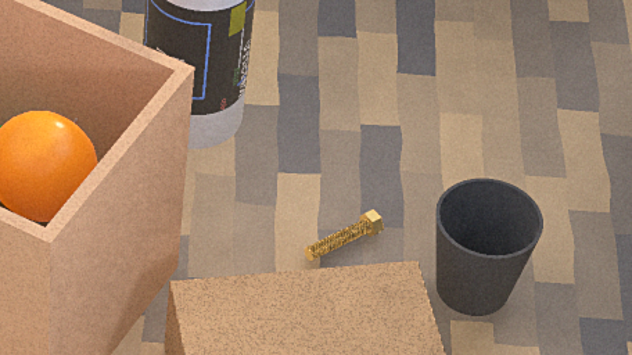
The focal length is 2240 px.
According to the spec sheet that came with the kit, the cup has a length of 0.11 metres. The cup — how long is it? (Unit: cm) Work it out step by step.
Physical size = 11.0 cm (your figure)
Answer: 11.0 cm
